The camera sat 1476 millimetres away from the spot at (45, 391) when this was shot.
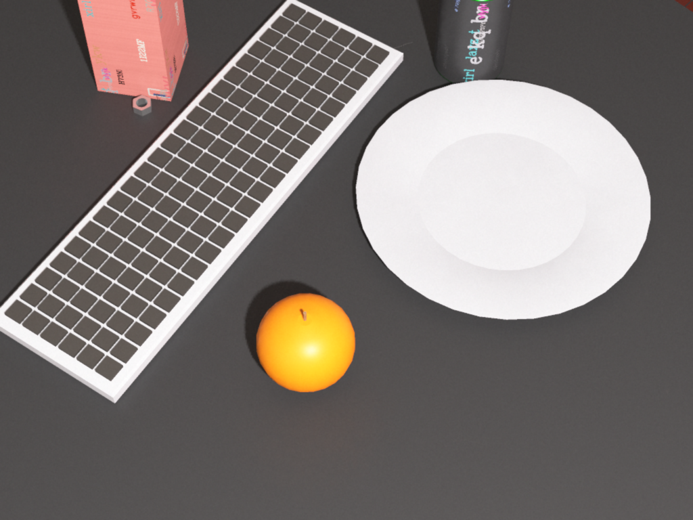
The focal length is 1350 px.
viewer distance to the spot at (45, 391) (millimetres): 1476
